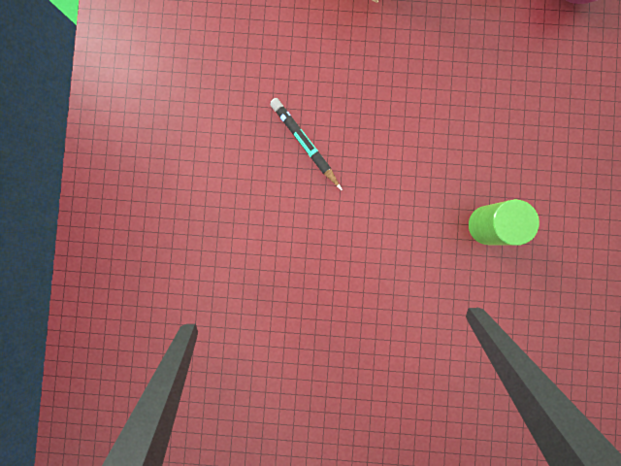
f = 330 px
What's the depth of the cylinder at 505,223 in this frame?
10.8 inches or so.

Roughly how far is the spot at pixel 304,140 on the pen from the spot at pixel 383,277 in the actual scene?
Just about 6 inches.

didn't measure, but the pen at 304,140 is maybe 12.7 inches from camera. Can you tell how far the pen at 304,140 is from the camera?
Roughly 12.3 inches.

